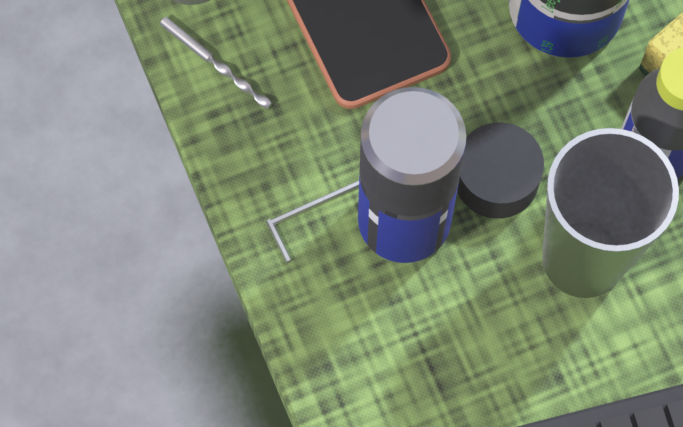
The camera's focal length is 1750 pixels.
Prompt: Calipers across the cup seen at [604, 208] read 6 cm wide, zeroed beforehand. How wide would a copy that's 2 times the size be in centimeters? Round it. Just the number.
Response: 12

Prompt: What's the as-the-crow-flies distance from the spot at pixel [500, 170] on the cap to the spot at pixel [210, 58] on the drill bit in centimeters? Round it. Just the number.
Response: 17

